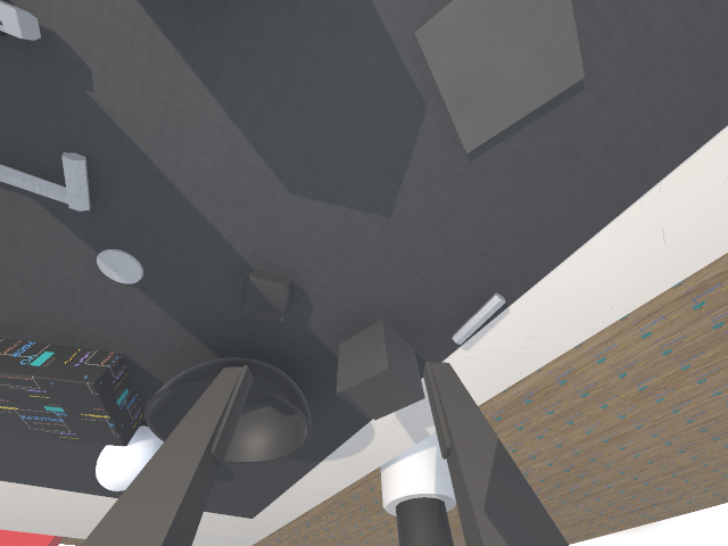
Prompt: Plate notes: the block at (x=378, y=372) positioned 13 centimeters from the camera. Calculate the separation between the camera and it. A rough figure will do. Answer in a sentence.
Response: It's 13 centimeters away.

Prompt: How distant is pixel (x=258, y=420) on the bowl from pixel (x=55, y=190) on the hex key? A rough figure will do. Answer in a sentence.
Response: It comes to 17 centimeters.

